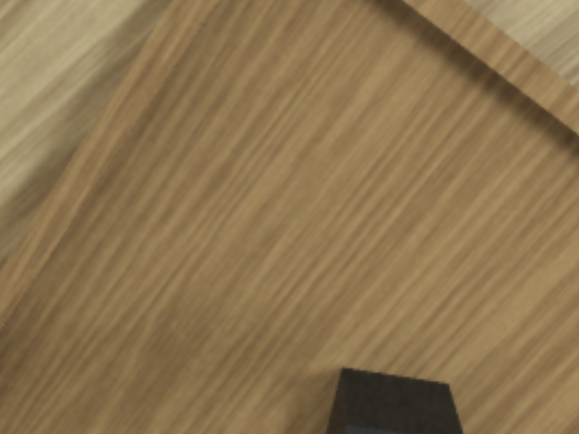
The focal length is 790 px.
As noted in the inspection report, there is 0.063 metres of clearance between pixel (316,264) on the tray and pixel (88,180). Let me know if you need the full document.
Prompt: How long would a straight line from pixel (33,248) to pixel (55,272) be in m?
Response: 0.021

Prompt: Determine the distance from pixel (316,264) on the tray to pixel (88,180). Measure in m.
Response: 0.063

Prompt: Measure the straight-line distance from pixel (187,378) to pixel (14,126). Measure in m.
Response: 0.083

